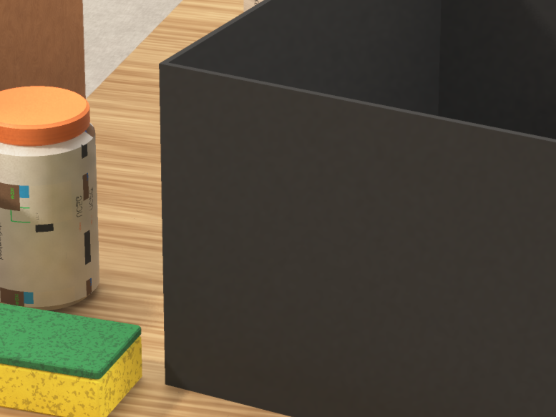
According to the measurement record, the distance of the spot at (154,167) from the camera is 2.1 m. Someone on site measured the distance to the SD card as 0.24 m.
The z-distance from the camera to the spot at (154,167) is 2.1 m.
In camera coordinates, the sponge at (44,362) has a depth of 1.7 m.
